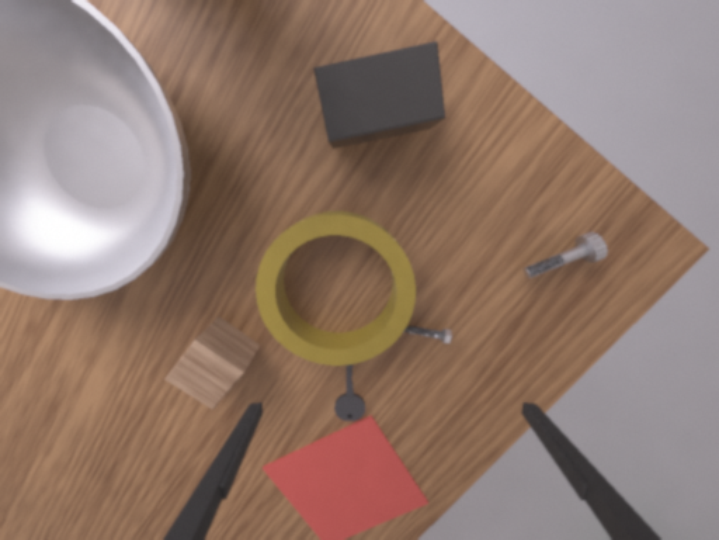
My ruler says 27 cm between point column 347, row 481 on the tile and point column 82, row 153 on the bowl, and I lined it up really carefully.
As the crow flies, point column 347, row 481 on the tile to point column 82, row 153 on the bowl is 27 cm.
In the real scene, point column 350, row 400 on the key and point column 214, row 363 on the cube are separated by 9.2 cm, point to point.
